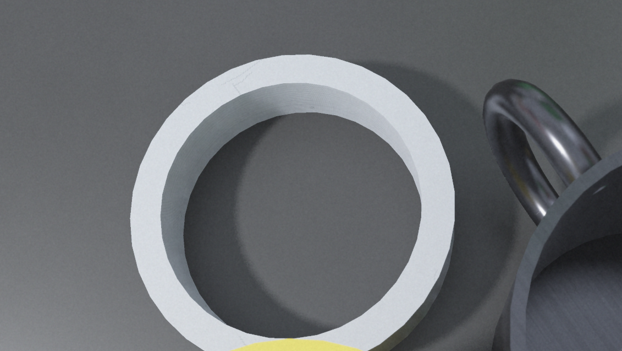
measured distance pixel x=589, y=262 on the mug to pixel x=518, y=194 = 0.032 m.
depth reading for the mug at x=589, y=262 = 0.257 m.
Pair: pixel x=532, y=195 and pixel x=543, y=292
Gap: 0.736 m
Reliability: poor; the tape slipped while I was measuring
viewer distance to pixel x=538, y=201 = 0.243 m.
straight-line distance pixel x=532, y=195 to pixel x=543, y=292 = 0.031 m.
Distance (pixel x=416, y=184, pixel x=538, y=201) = 0.043 m.
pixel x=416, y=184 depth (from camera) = 0.274 m.
